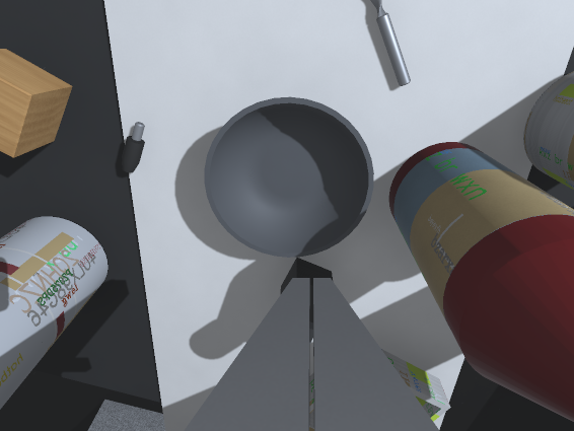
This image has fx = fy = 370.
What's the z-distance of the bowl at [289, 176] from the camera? 0.238 meters
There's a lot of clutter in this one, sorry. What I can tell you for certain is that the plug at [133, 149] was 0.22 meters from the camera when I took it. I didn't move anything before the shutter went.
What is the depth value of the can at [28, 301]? 0.194 meters
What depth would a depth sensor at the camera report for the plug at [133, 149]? 0.22 meters
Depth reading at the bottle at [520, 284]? 0.114 meters
